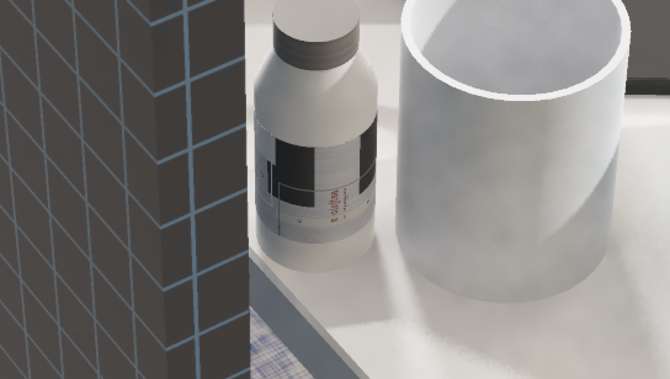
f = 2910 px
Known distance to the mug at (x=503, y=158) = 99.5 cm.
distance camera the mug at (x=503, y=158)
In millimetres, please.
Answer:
995 mm.
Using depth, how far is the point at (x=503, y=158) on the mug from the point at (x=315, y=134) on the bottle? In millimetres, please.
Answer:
66 mm.
